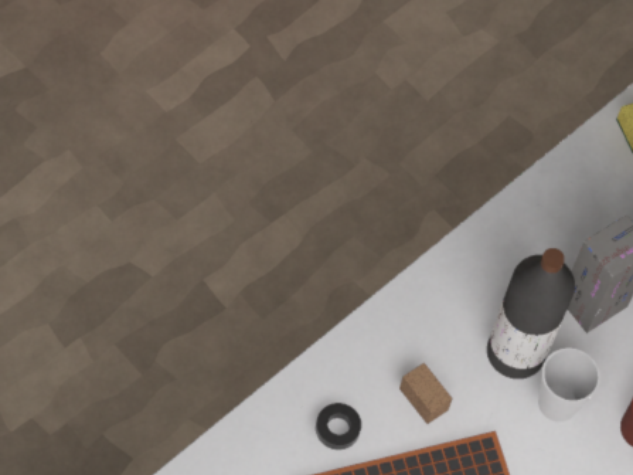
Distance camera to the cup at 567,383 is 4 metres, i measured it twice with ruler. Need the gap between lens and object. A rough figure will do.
That's 4 metres.
